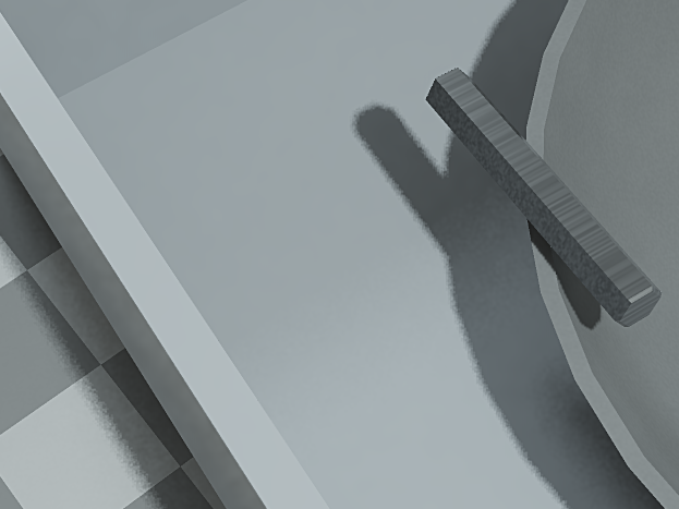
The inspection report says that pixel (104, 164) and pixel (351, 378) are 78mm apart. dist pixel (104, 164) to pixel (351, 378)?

78mm

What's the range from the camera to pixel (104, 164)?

The camera is 321mm from pixel (104, 164).

